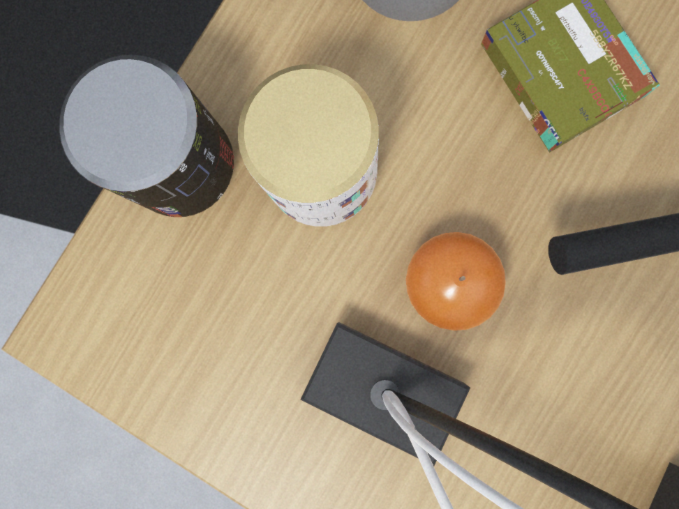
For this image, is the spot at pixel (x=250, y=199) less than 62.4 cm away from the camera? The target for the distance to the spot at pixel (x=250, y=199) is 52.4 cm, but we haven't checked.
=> Yep.
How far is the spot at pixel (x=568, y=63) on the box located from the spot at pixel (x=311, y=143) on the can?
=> 19.1 cm.
